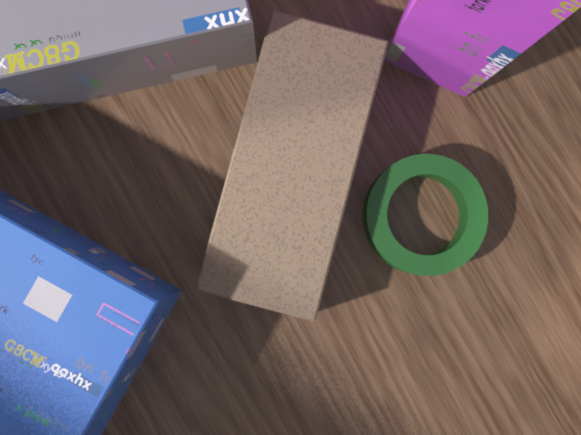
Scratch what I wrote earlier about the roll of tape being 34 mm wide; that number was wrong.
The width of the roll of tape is 49 mm.
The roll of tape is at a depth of 383 mm.
